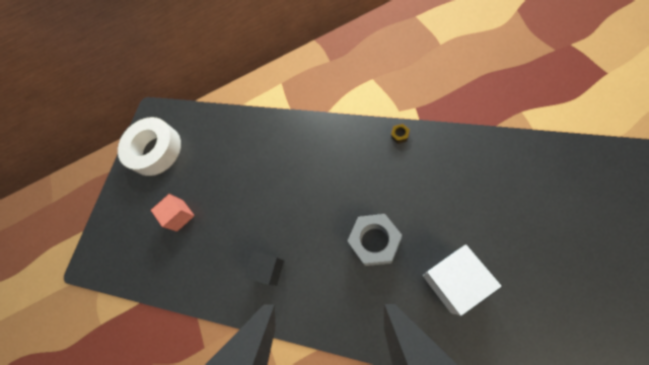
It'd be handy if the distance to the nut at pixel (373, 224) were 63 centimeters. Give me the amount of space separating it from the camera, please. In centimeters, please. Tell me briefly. Roughly 26.8cm.
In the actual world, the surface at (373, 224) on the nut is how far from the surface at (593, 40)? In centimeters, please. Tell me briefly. I'd say 28.6cm.
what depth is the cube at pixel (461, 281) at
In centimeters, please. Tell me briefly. Depth: 22.5cm.
